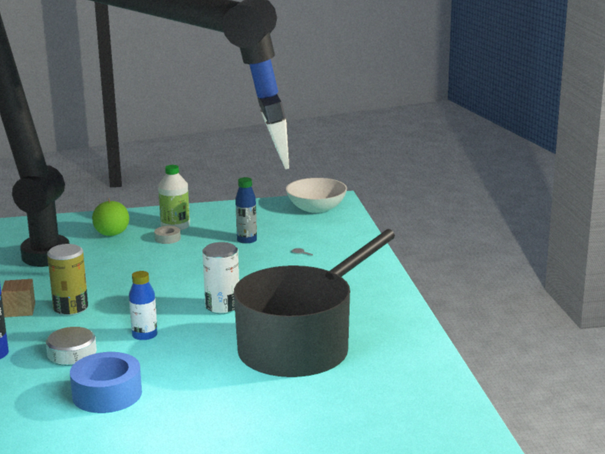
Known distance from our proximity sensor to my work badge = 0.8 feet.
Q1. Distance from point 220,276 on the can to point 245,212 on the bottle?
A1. 1.1 feet

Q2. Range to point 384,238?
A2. 6.6 feet

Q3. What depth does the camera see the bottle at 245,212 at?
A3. 7.6 feet

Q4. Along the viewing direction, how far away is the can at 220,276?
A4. 6.5 feet

